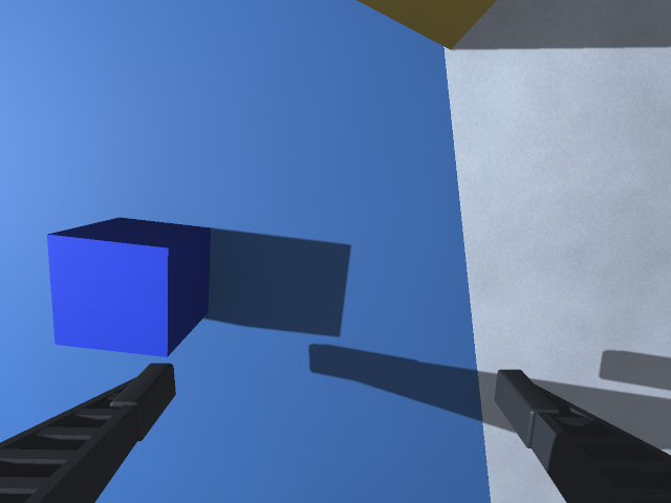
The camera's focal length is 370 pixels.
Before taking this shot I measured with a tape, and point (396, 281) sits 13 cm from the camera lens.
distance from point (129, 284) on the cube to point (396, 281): 8.3 cm
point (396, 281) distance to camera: 13 cm
